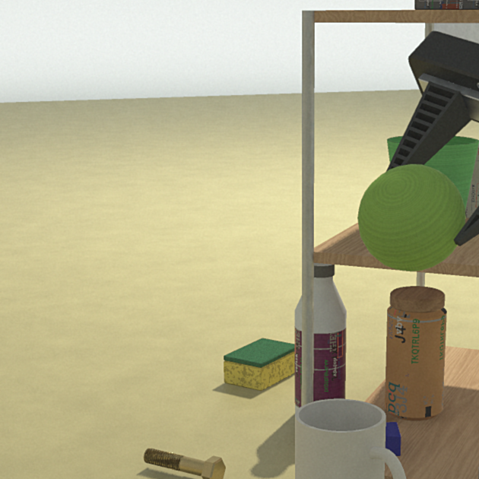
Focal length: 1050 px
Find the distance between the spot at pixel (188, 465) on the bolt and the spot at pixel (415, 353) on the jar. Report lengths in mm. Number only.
270
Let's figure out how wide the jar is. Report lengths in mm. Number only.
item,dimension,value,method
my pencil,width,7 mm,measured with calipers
61
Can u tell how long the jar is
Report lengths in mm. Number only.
145
